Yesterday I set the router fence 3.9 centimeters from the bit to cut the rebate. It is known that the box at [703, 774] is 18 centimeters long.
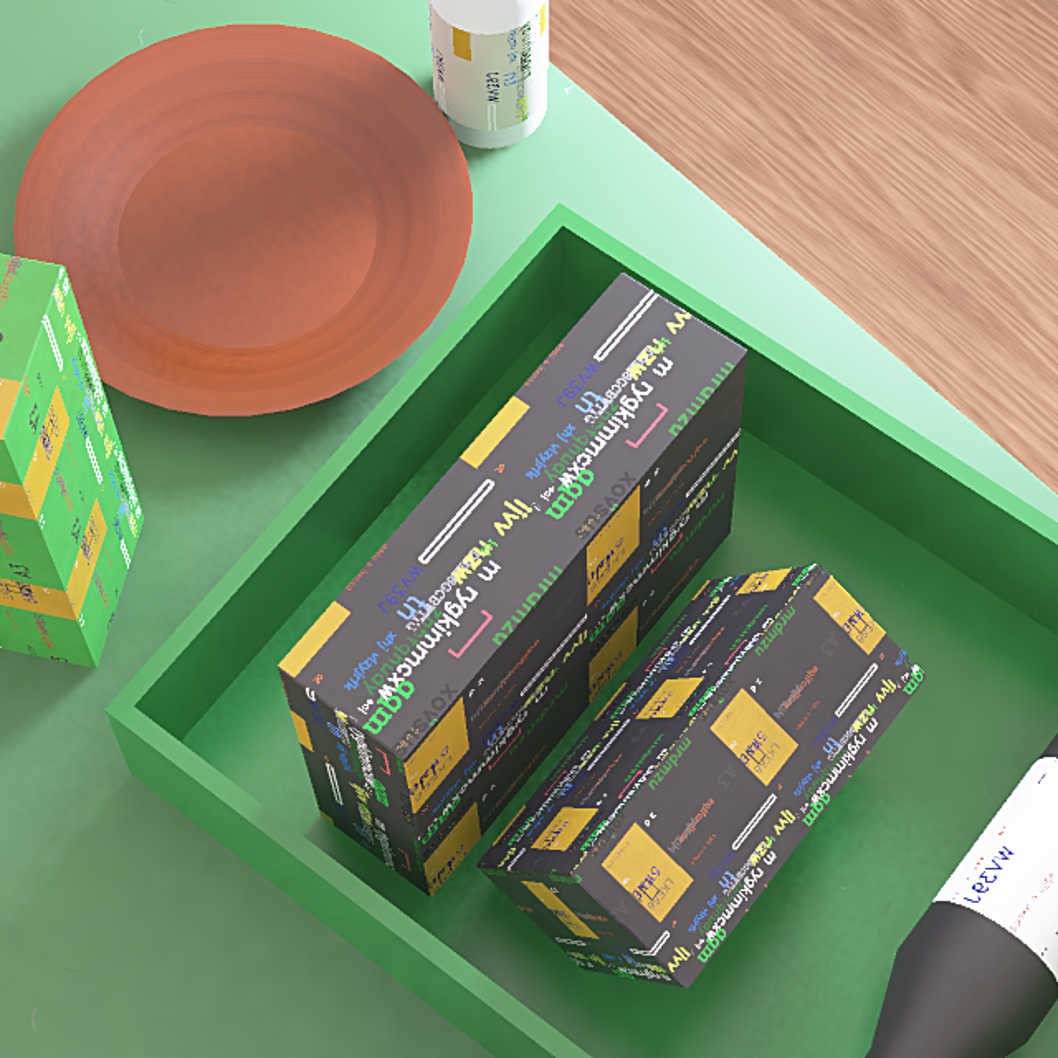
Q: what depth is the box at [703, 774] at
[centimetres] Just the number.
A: 95.5
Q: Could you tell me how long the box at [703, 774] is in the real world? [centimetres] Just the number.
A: 18
